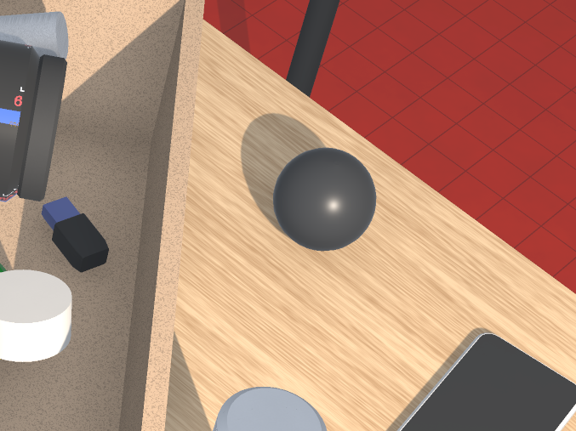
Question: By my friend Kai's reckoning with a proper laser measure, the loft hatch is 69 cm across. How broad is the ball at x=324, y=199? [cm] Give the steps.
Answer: Depth ≈ 121.1 cm
Edge pixels: (273, 199), (375, 199)
Span in the image = 375 − 273 = 102 px
Focal length ≈ 2110 px
Physical span = depth × span in the image / focal length = 121.1 × 102 / 2110 = 5.9 cm
